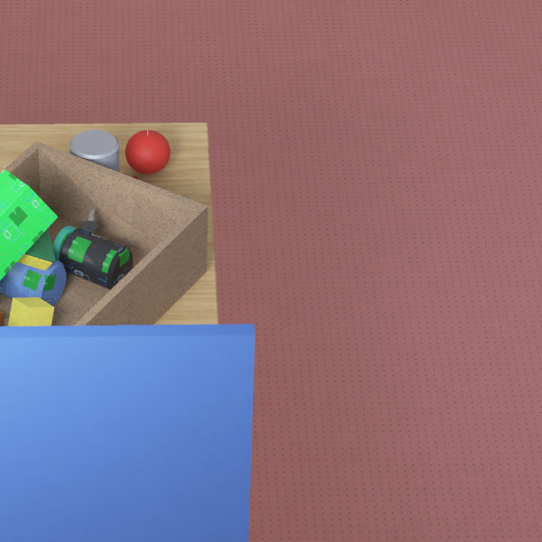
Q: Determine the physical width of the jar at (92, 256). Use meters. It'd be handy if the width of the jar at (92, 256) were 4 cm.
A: Maybe 0.07 meters.
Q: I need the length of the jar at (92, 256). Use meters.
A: Roughly 0.12 meters.
